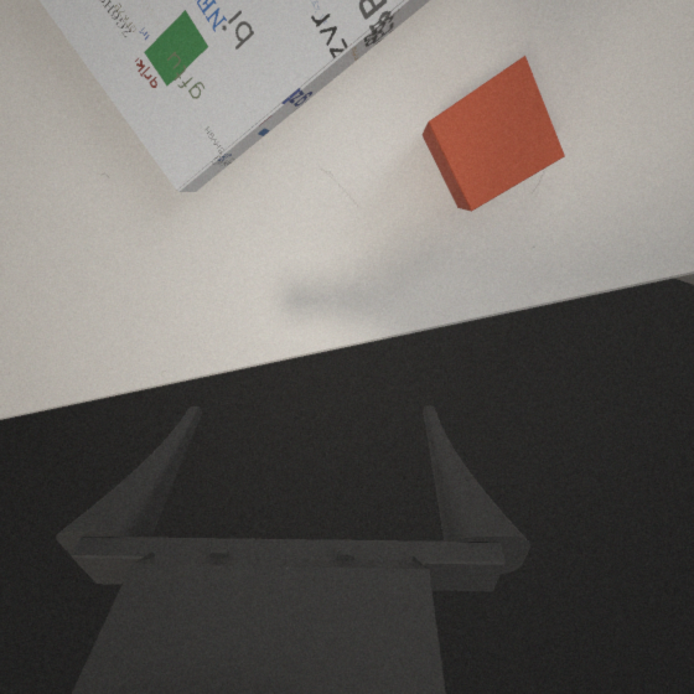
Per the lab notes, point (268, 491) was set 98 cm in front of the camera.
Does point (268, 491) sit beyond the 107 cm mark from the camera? no
